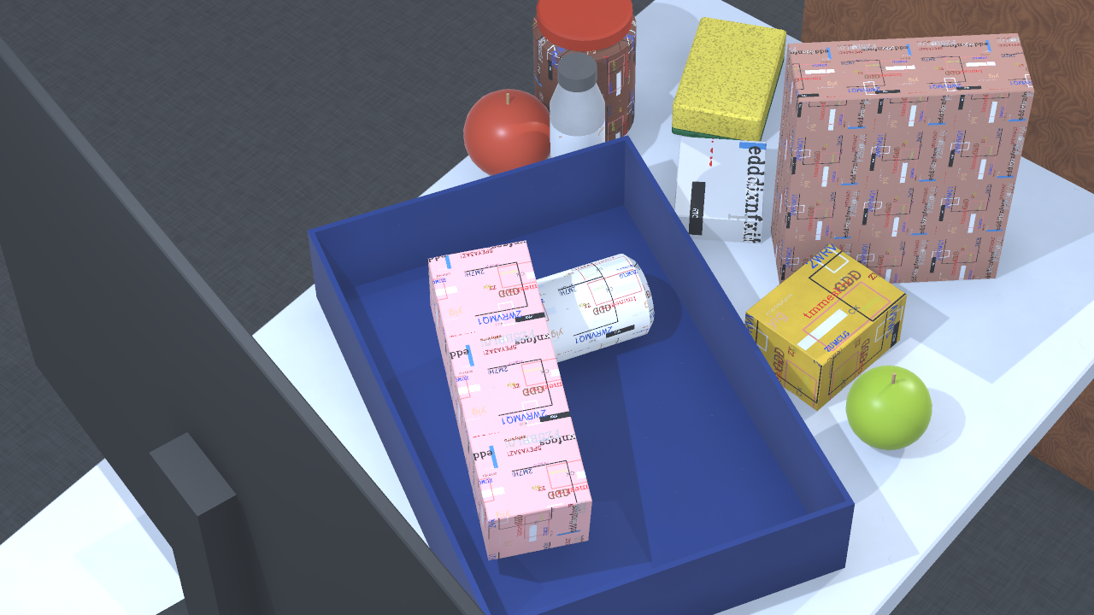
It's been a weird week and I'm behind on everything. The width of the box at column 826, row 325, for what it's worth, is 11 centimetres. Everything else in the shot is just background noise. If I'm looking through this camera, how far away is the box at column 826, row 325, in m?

1.69

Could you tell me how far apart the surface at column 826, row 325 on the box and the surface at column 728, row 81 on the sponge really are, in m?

0.3

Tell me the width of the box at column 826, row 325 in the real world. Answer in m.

0.11

